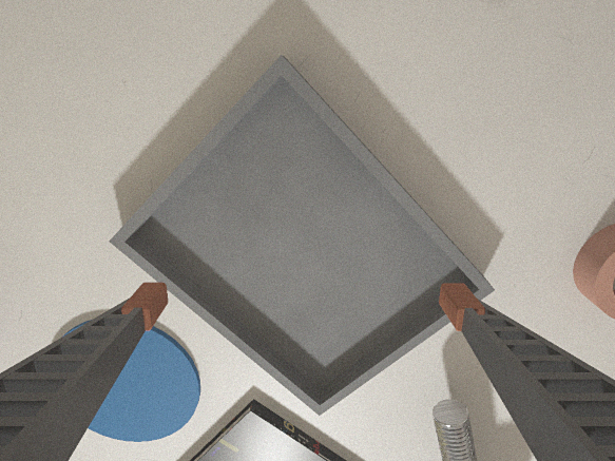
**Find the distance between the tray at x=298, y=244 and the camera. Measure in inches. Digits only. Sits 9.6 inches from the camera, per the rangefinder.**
9.6

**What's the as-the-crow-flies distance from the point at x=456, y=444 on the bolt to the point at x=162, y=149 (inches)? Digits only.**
9.8

